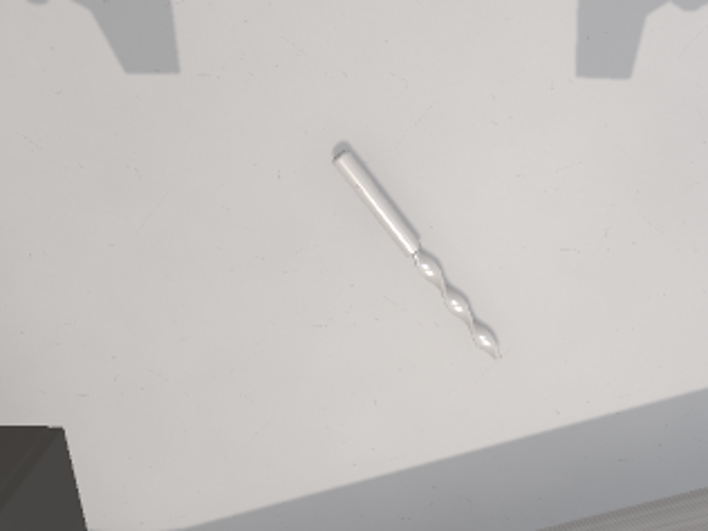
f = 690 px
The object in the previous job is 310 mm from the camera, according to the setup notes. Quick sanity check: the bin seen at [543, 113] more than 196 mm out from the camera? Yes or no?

No

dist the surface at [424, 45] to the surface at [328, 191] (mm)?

Roughly 41 mm in a straight line.

